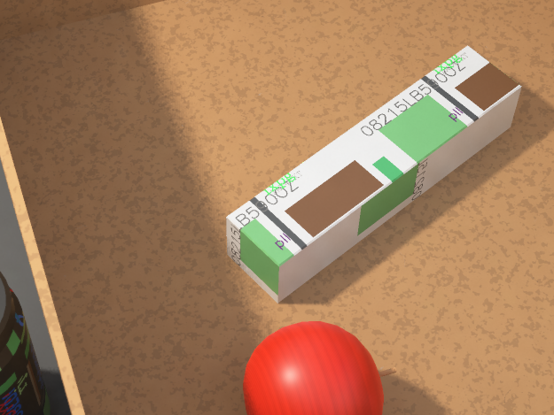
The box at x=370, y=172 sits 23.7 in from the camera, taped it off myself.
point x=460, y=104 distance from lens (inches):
24.7
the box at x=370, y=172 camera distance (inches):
23.7
